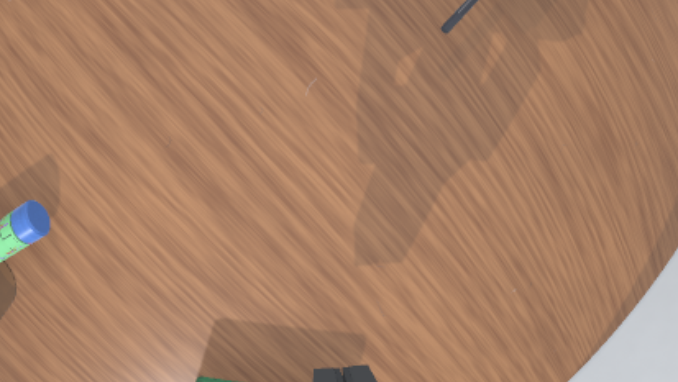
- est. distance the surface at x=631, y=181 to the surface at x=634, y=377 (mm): 186
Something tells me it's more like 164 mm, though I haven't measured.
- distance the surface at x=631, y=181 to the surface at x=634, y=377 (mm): 186
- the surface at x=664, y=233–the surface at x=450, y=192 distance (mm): 167
